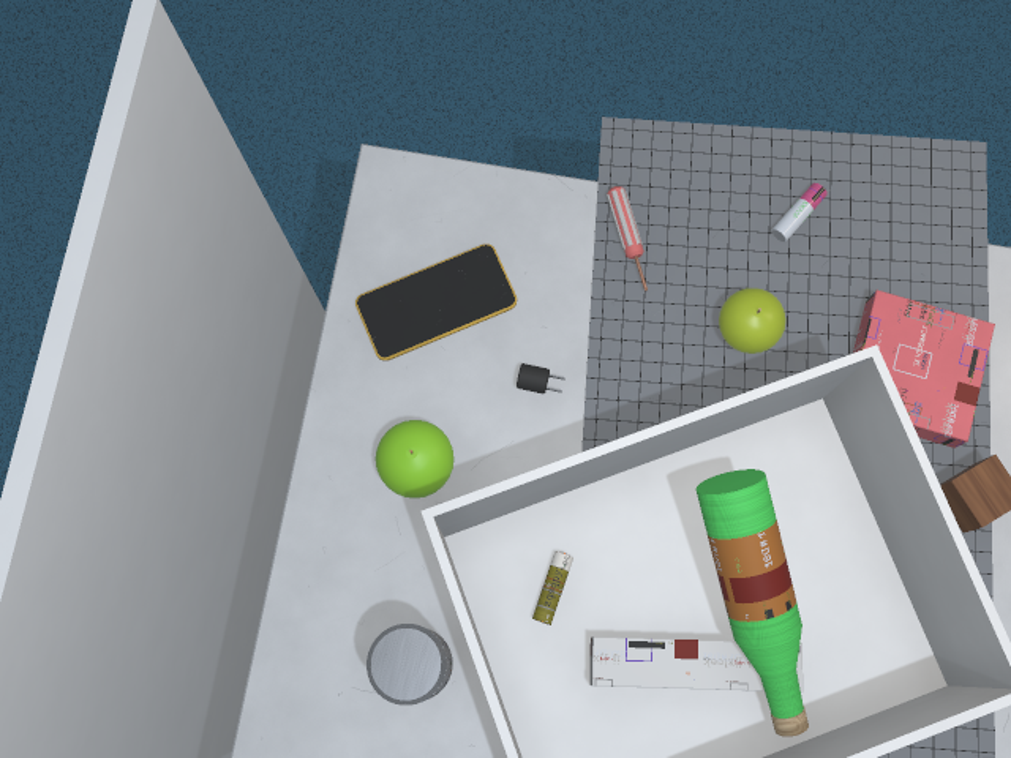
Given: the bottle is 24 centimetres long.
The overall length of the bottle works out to 24 centimetres.
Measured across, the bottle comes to 6 centimetres.
